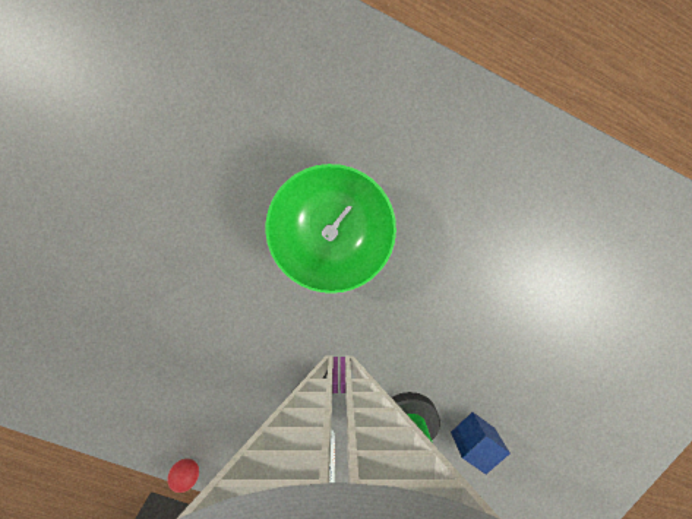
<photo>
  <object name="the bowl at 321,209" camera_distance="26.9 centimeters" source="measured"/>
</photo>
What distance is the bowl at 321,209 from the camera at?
26.9 centimeters.
